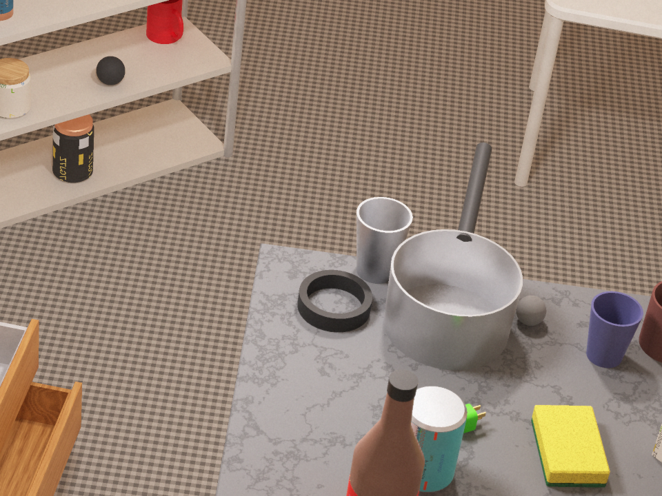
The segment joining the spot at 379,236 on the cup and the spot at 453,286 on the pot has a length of 14 cm.
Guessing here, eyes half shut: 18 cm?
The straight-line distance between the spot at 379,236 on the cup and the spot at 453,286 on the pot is 14 cm.
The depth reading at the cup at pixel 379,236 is 232 cm.
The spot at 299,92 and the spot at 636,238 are 84 cm apart.
